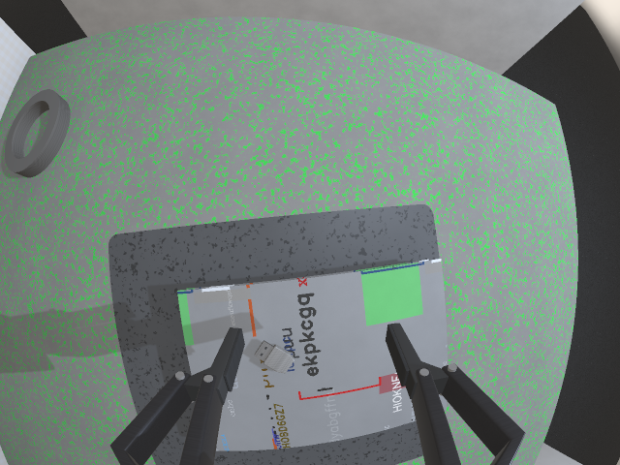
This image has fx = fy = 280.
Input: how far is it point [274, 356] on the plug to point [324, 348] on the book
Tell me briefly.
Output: Just about 3.9 cm.
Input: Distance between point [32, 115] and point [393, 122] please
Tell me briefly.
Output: ~44.6 cm
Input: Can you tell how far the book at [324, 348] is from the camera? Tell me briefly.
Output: I'd estimate 20.1 cm.
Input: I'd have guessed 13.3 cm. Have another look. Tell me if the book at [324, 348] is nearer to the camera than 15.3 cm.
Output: no
